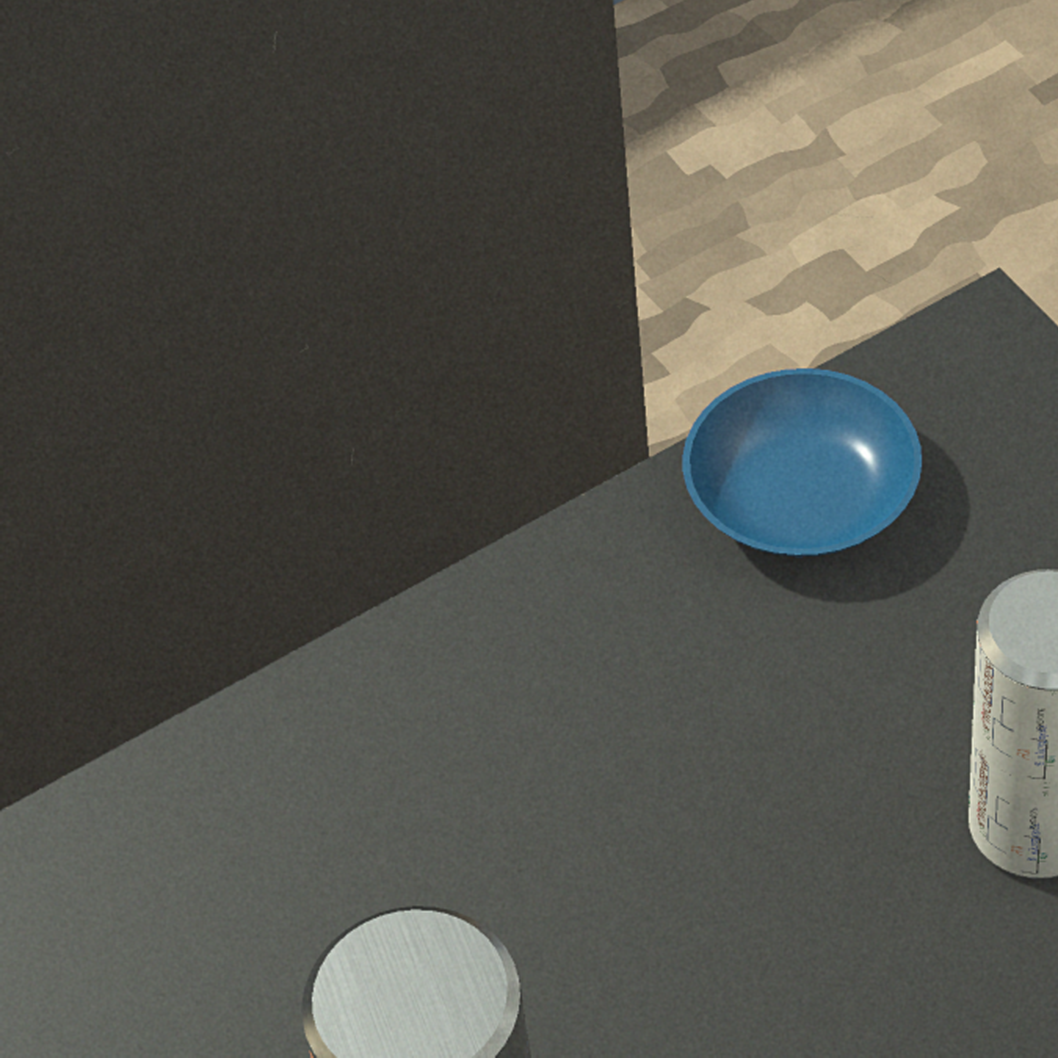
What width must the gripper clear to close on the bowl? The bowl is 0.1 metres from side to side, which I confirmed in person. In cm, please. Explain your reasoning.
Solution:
Physical size = 10.0 cm (as stated)
So the width is 10.0 cm.
